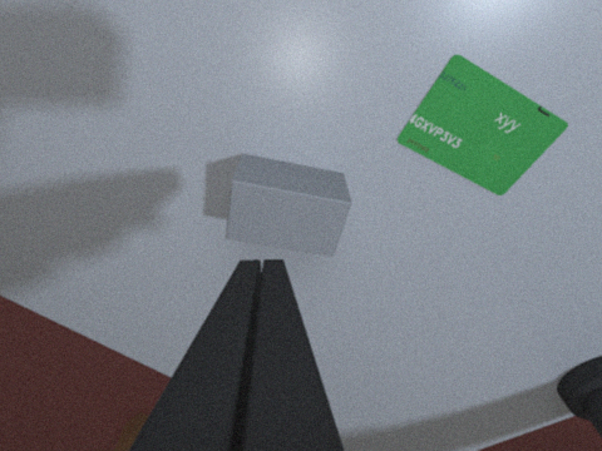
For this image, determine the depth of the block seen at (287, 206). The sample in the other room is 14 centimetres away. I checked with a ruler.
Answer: 17.8 centimetres
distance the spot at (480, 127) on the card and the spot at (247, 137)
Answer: 14 centimetres
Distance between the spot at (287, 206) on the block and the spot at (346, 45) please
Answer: 9.1 centimetres
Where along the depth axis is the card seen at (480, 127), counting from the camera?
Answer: 19.5 centimetres
